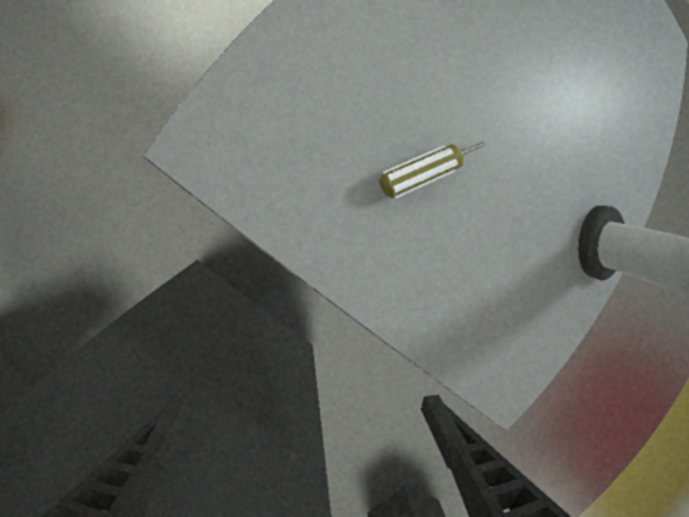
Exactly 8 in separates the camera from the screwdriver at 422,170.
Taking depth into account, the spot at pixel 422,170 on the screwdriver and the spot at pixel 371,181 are 1.5 in apart.
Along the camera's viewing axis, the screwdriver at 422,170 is 8 in out.
